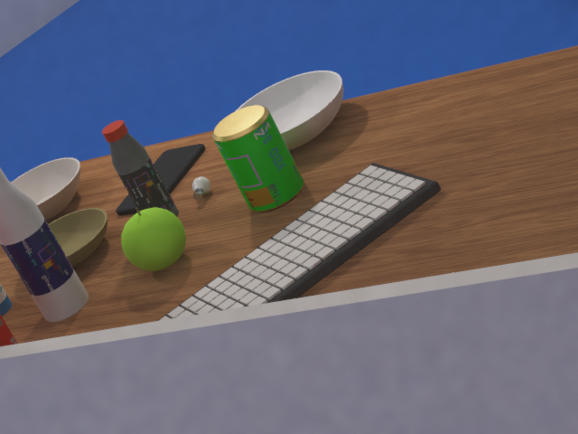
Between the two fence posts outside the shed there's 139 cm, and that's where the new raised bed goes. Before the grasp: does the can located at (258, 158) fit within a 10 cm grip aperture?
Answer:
Yes
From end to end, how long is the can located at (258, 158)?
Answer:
Approx. 13 cm
